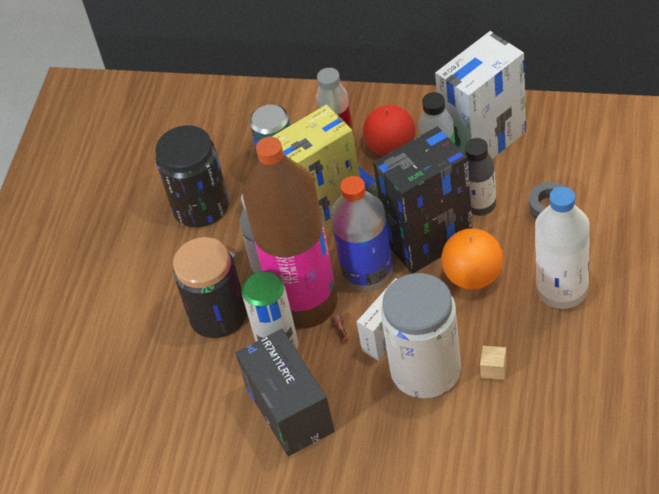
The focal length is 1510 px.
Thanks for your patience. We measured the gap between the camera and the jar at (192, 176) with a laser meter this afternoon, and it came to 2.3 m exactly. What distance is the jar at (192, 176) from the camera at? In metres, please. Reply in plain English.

It's 2.3 m.

